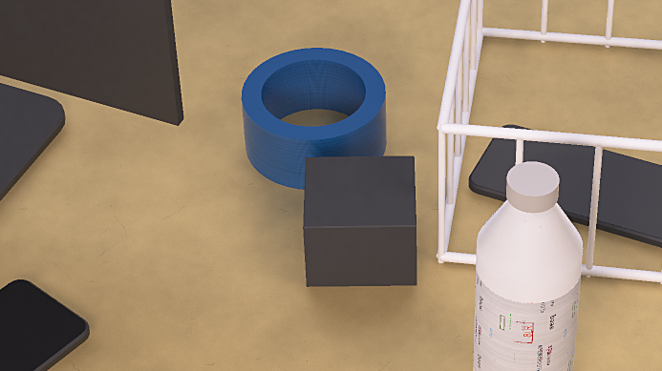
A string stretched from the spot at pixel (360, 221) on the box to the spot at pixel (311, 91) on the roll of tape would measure 19 centimeters.
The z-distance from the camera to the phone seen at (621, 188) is 128 centimeters.
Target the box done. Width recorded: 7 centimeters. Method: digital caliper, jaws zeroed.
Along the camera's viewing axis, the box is 113 centimeters out.
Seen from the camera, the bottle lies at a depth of 100 centimeters.
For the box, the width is 7 centimeters.
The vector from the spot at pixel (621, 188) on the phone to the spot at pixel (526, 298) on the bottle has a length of 23 centimeters.
